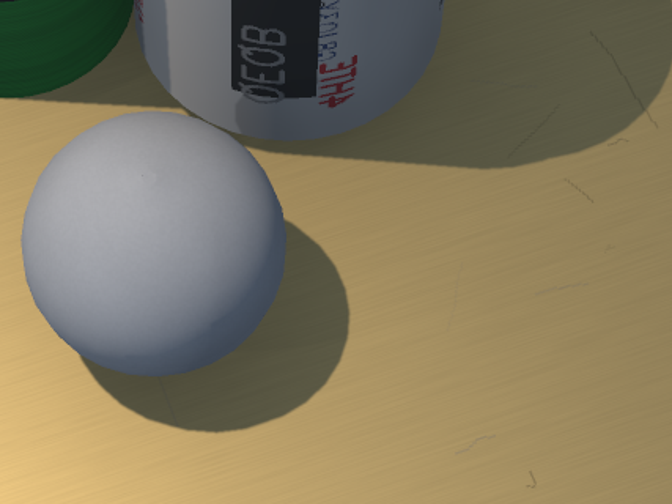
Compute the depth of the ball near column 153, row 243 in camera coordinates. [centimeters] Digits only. 50.6
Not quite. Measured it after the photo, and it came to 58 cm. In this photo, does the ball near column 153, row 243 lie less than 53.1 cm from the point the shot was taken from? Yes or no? No
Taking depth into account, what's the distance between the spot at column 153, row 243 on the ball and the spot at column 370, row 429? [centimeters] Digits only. 8.3
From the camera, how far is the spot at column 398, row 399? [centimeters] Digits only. 63.1
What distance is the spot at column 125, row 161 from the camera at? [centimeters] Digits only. 58.7
